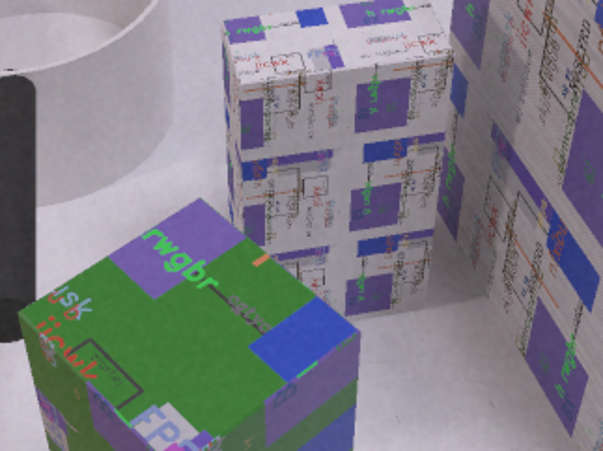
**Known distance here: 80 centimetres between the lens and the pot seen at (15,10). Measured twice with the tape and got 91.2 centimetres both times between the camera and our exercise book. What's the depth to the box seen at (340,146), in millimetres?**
551

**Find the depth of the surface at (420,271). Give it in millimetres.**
628

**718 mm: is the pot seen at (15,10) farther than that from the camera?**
yes

